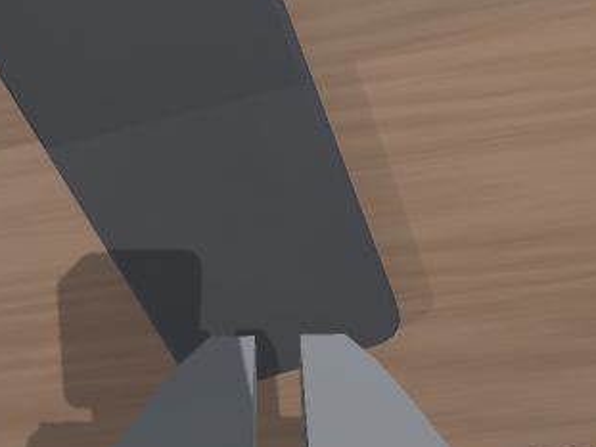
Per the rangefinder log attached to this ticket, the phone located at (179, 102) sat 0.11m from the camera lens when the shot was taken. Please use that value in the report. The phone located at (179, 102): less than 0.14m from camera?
yes
